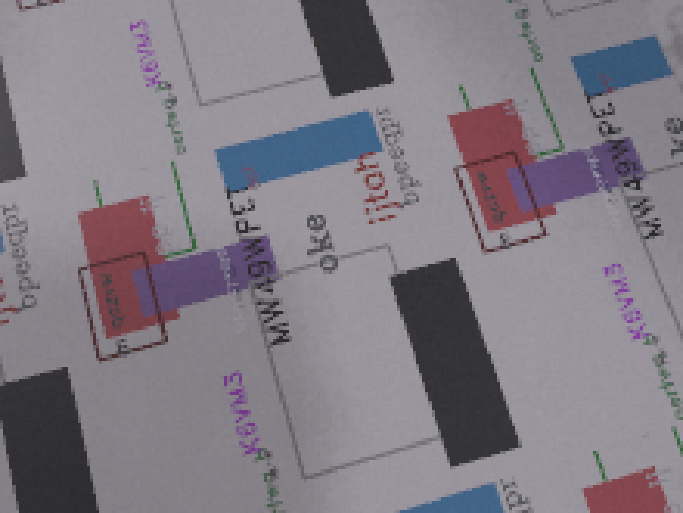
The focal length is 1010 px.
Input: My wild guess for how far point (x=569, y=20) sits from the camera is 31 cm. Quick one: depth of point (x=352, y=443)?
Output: 19.7 cm
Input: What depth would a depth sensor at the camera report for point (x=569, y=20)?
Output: 22.5 cm
